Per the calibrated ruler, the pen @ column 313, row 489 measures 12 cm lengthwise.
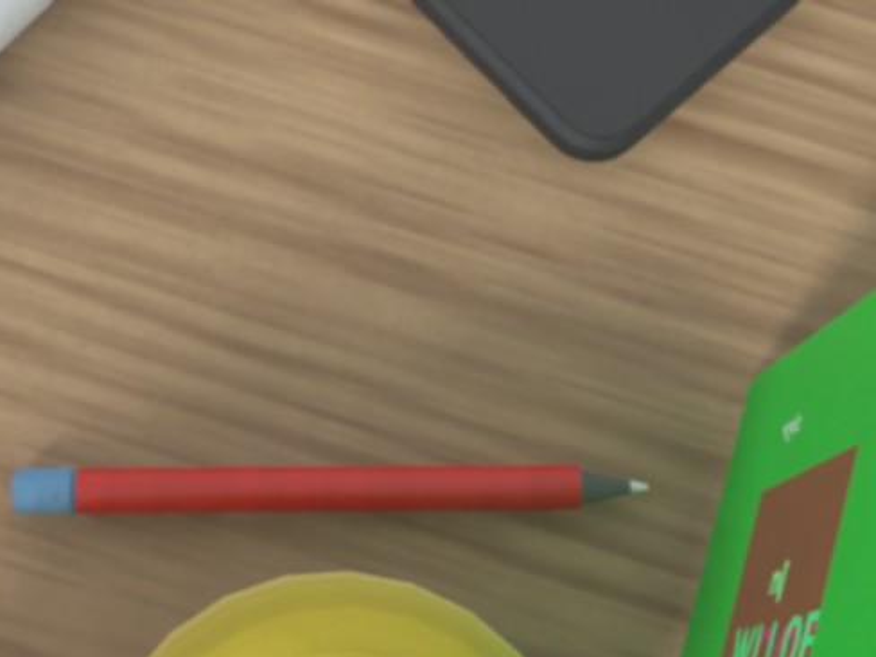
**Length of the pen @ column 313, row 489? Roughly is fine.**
12 cm

